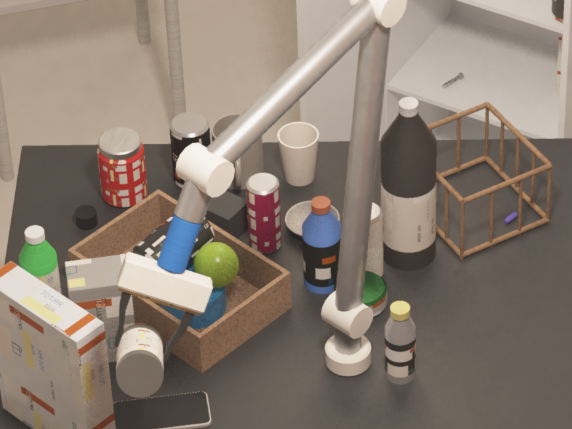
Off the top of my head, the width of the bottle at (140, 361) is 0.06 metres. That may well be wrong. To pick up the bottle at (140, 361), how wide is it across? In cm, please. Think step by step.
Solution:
Distance from the camera ≈ 343.4 cm
Edge pixels: (116, 360), (163, 360)
Size in the image = 163 - 116 = 47 px
Focal length ≈ 2540 px
True size = distance from the camera * size in the image / focal length = 343.4 * 47 / 2540 = 6.4 cm
